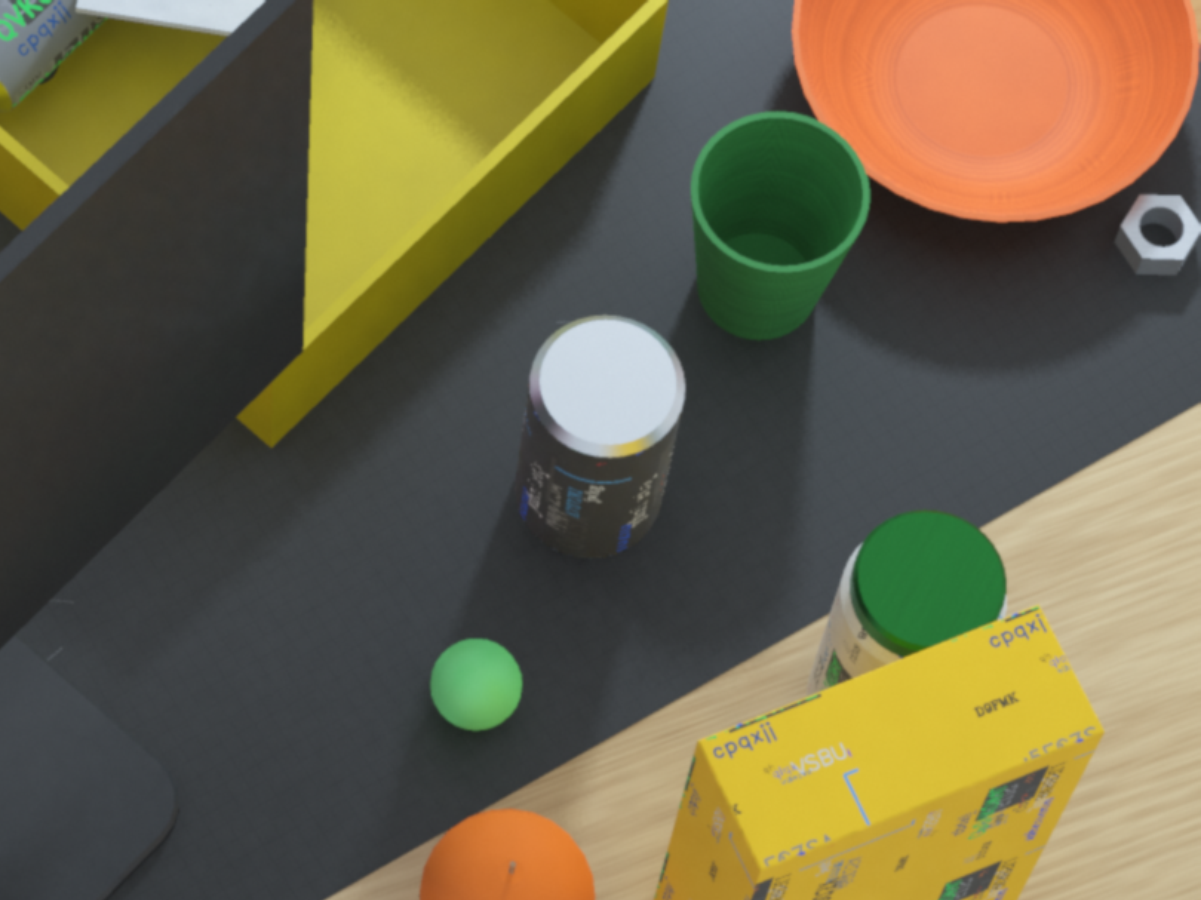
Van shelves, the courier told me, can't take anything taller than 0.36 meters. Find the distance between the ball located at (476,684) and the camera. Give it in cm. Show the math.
Physical span: about 3.9 cm
Edge pixels: (444, 652), (508, 716)
Apparent span = sqrt((508 - 444)^2 + (716 - 652)^2) = 91 px
Focal length: about 4560 px
Distance = focal length * physical span / apparent span = 4560 * 3.9 / 91 = 195.4 cm
